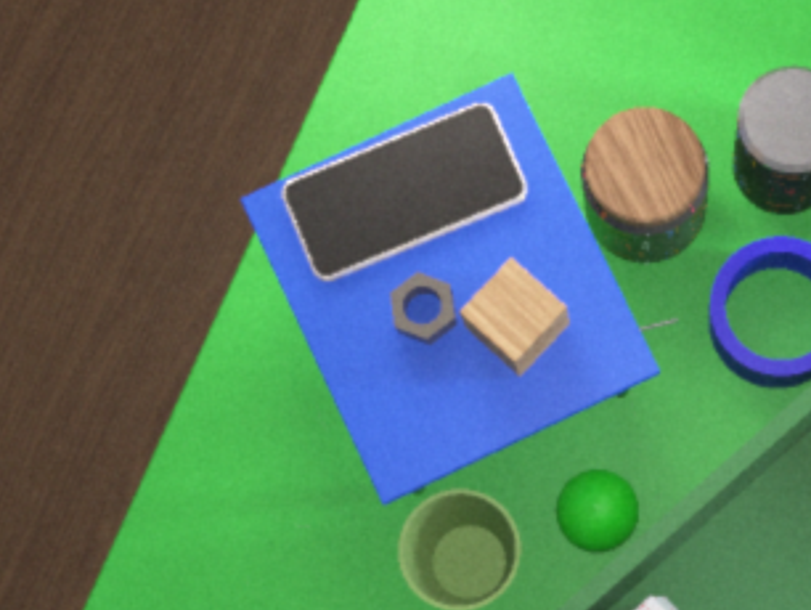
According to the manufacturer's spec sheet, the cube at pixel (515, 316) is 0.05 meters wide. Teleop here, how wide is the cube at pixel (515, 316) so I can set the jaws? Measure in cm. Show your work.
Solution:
Real size ≈ 5.0 cm (your figure)
There's nothing to calculate: the width is 5.0 cm.
